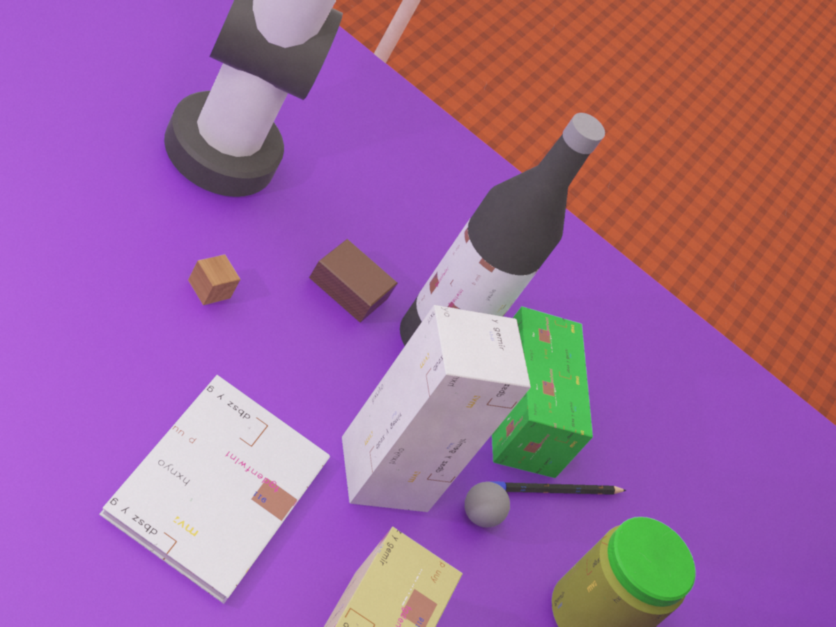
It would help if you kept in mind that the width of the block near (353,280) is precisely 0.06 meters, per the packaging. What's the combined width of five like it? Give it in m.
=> 0.3
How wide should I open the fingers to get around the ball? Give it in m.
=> 0.03
